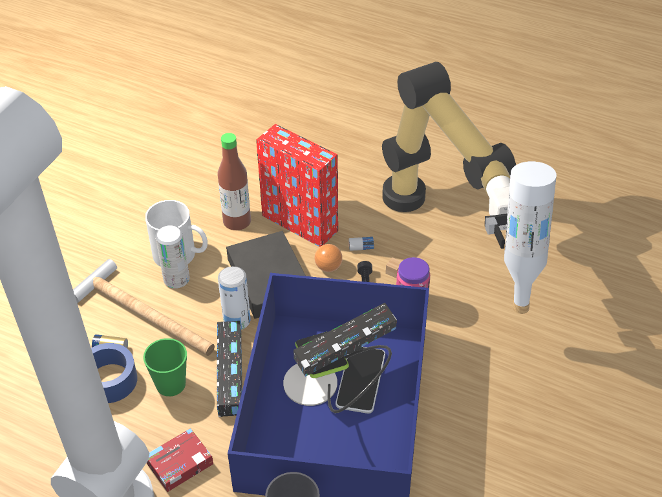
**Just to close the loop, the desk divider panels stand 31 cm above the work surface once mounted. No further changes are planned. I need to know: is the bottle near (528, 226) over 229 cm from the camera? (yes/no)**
No

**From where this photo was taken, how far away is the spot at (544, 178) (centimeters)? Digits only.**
179

